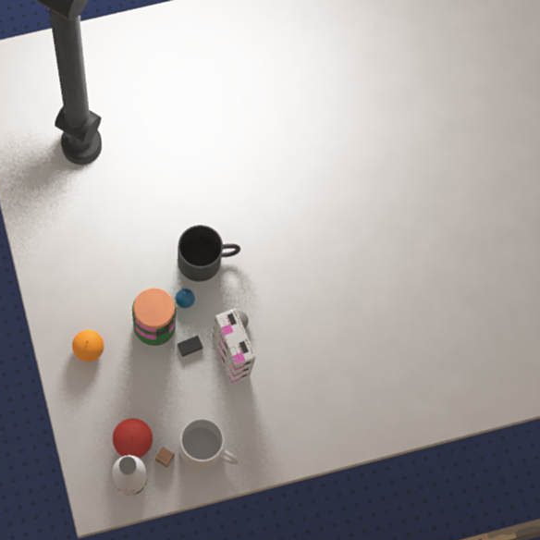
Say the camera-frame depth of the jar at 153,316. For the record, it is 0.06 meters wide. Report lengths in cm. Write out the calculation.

Actual size = 6.0 cm (from the question)
Opposite edges: (132, 316), (175, 316)
Apparent size = 175 - 132 = 43 px
Focal length ≈ 1260 px
Depth = focal length * actual size / apparent size = 1260 * 6.0 / 43 = 175.8 cm
